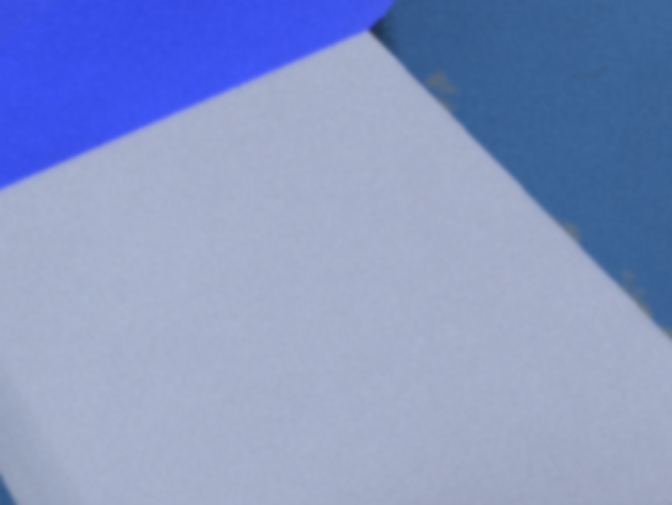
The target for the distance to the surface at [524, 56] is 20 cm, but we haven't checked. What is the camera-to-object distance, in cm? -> 20.7 cm
